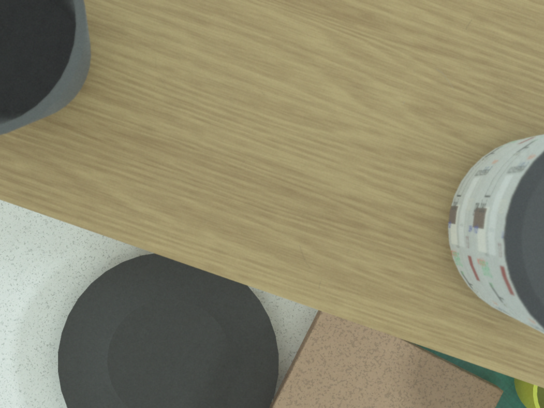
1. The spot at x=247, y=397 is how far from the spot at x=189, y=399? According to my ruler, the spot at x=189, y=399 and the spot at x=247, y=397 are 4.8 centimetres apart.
No need to estimate: it's 4.8 centimetres.
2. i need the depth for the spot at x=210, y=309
The camera is 106.9 centimetres from the spot at x=210, y=309.
